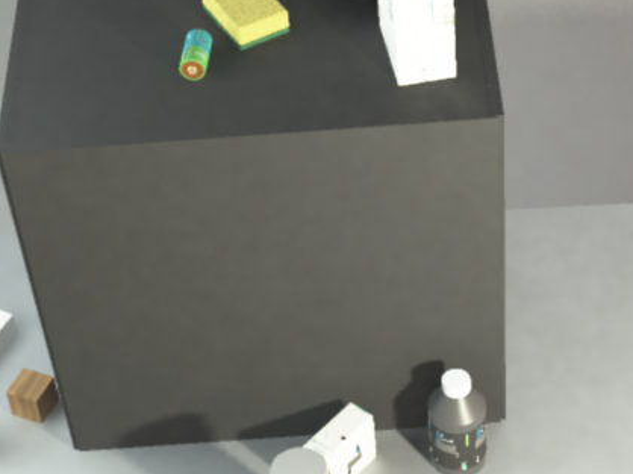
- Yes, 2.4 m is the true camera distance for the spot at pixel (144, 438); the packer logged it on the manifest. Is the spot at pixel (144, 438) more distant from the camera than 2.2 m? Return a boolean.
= True
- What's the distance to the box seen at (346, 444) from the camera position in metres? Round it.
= 2.3
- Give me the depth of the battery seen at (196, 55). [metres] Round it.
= 2.1
